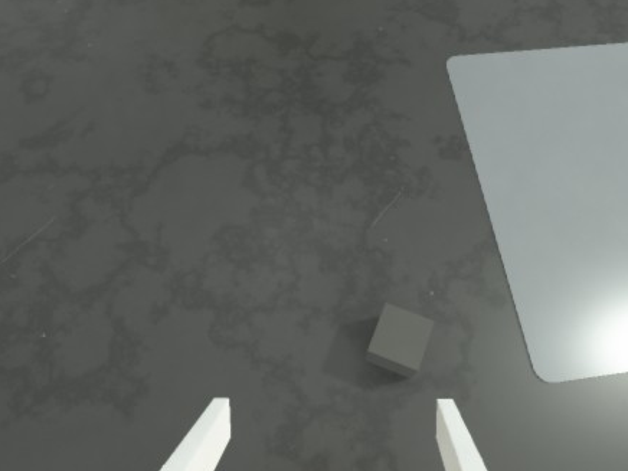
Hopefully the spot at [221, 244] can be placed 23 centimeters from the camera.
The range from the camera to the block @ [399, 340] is 23.8 centimeters.
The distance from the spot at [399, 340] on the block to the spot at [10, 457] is 21.3 centimeters.
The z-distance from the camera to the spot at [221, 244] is 30.1 centimeters.
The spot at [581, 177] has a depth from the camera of 30.4 centimeters.
